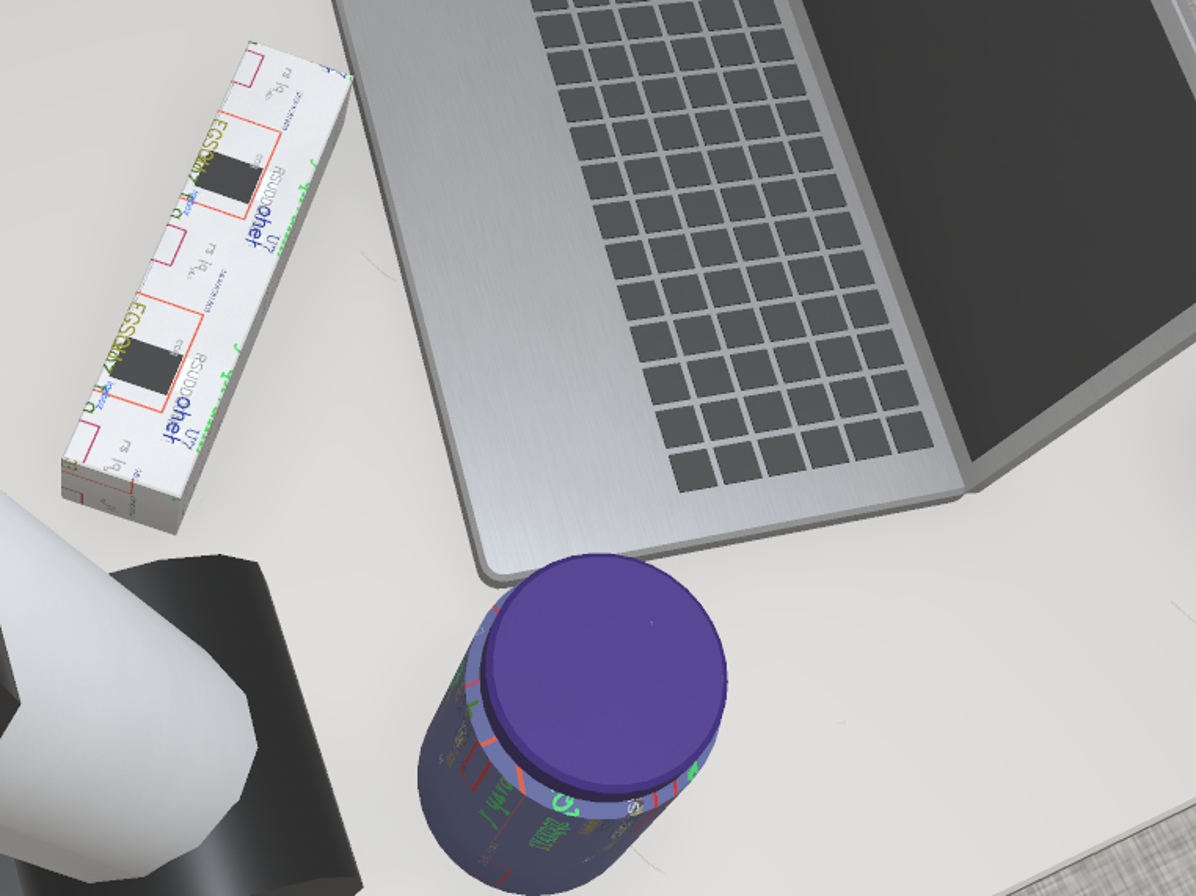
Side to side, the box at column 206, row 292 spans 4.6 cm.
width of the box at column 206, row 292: 4.6 cm
